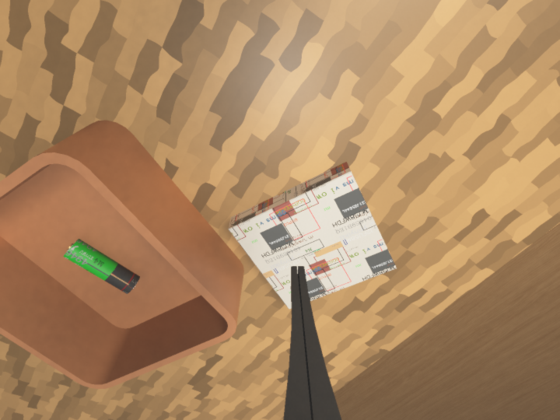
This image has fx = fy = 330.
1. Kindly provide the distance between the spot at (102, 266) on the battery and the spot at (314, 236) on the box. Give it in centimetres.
around 20.8 centimetres
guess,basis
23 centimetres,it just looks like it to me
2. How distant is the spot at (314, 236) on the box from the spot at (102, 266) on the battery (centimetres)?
around 20.8 centimetres
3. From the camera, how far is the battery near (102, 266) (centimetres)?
around 31.9 centimetres
